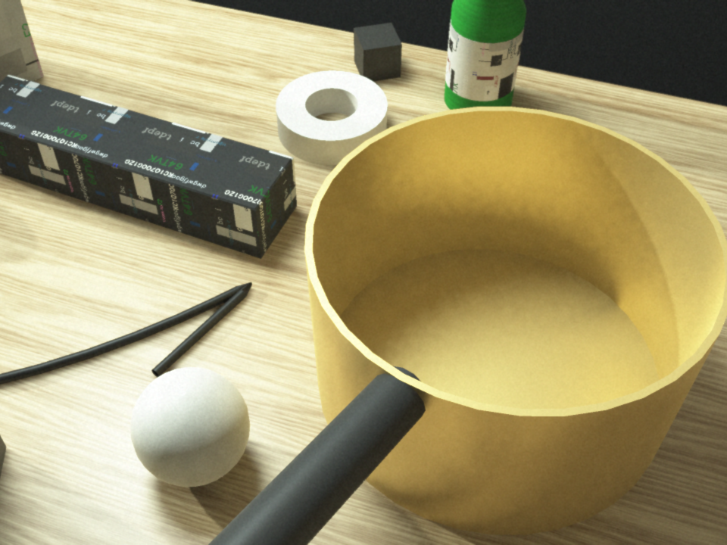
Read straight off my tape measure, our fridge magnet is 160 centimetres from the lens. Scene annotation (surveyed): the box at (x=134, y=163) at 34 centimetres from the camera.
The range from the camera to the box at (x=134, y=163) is 34 centimetres.
